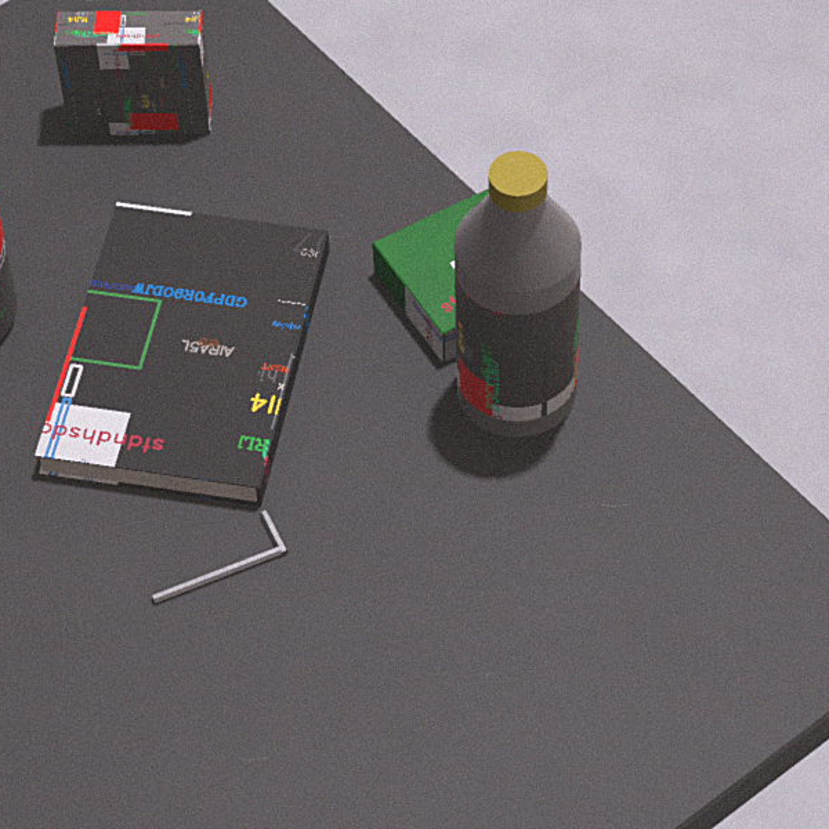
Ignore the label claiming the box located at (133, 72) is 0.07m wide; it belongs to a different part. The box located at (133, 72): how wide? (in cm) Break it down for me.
Distance from the camera ~ 174.1 cm
Opposite edges: (58, 73), (208, 71)
Apparent span = sqrt((208 - 58)**2 + (73 - 71)**2) = 150 px
Focal length ~ 3030 px
Real span = distance from the camera * apparent span / focal length = 174.1 * 150 / 3030 = 8.6 cm
